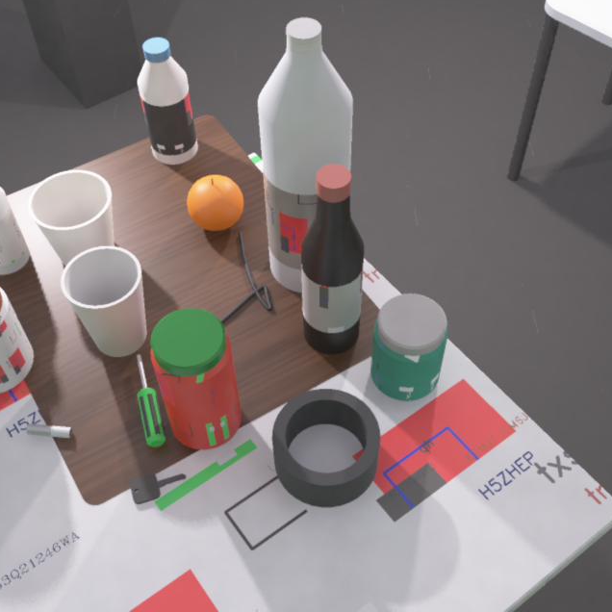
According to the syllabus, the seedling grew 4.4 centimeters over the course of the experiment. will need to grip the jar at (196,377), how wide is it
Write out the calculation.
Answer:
Distance ≈ 73.2 cm
Opposite edges: (161, 389), (233, 368)
Span in the image = √((233 - 161)² + (389 - 368)²) = 75 px
Focal length ≈ 830 px
Actual span = distance × span in the image / focal length = 73.2 × 75 / 830 = 6.6 cm
